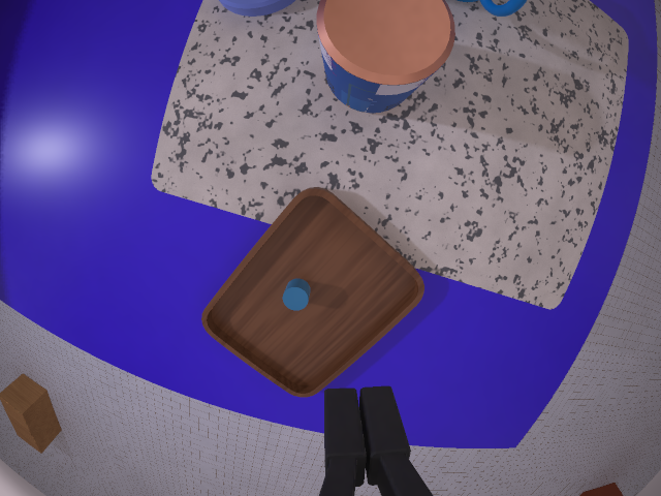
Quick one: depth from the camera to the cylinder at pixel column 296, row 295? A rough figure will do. 27 cm
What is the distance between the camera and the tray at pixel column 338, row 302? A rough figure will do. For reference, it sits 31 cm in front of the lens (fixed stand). 31 cm
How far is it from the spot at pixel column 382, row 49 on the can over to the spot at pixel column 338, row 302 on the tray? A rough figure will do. 23 cm
